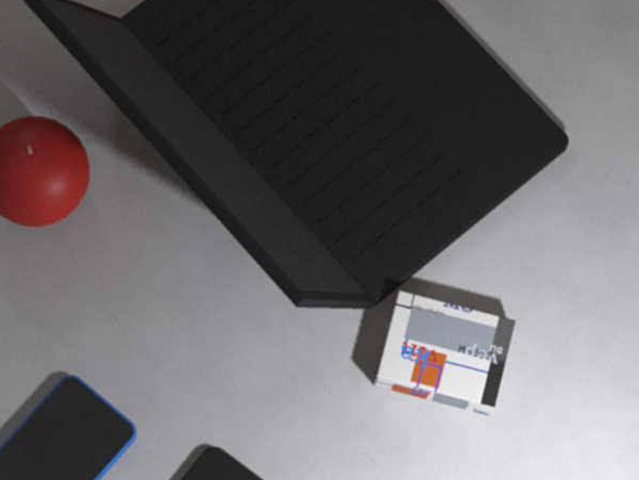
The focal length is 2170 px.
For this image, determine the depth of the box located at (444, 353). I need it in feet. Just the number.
5.2
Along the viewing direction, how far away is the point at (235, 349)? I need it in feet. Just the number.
5.3
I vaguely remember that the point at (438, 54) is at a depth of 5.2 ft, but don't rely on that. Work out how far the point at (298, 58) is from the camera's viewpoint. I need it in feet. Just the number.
5.5
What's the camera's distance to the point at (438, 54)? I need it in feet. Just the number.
5.5
